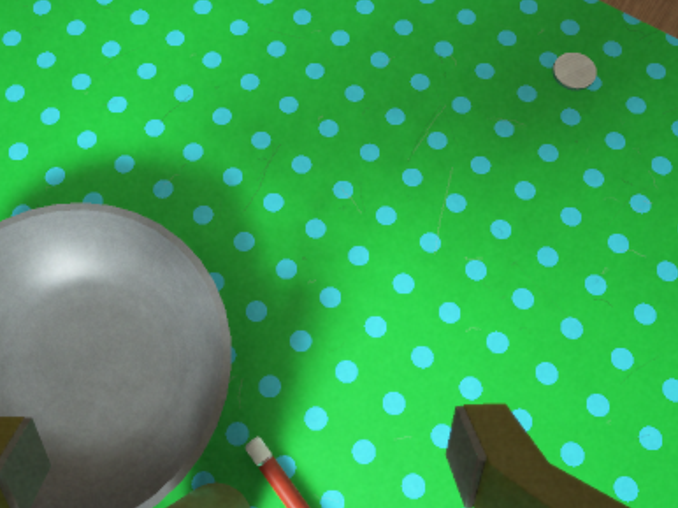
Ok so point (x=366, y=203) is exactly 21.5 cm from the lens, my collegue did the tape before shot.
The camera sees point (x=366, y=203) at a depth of 21.5 cm.
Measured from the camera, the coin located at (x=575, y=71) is 24.3 cm away.
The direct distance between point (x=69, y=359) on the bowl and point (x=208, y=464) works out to 6.7 cm.
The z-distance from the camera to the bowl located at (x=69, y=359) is 17.8 cm.
